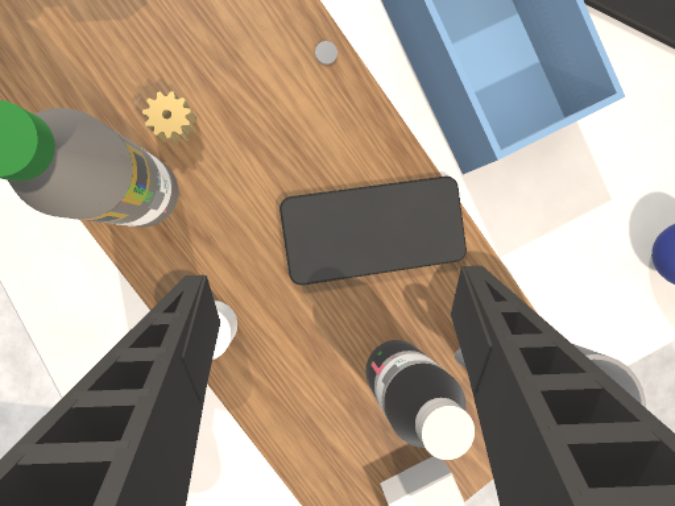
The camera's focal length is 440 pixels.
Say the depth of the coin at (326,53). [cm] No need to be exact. 35
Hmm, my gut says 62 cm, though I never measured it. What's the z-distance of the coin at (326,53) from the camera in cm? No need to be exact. 35
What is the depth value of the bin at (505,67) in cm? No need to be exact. 37
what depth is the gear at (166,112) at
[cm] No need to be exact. 33
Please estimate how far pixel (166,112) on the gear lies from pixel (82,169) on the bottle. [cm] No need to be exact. 14
